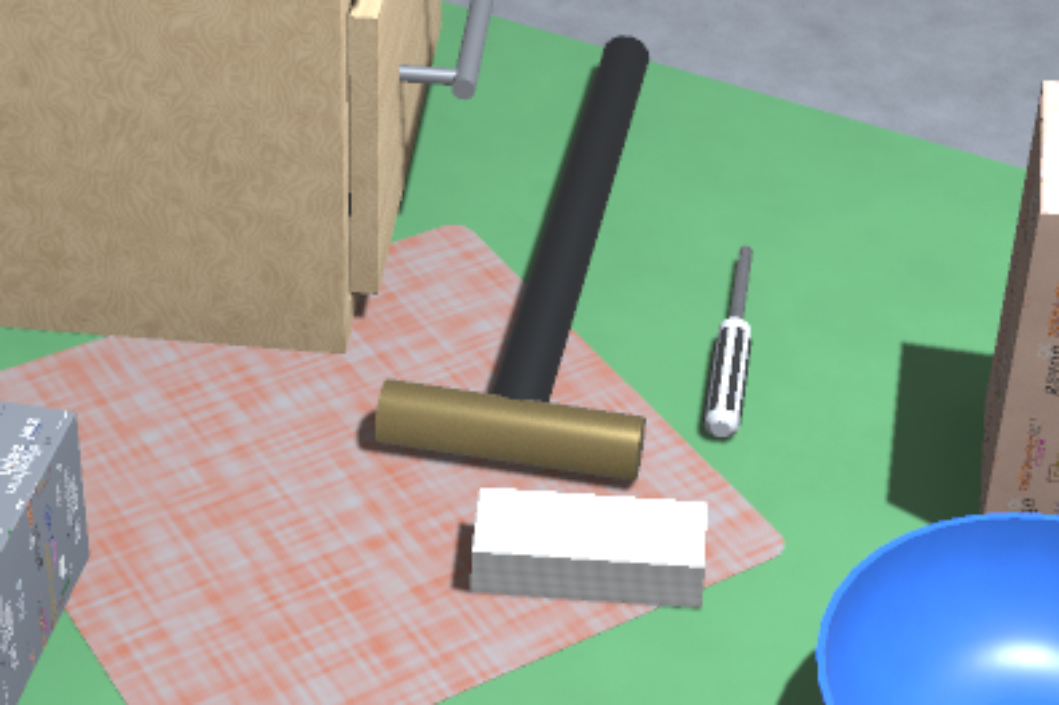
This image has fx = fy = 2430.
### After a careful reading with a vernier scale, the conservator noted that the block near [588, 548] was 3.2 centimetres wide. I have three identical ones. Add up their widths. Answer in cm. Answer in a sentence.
That comes to 9.6 cm.

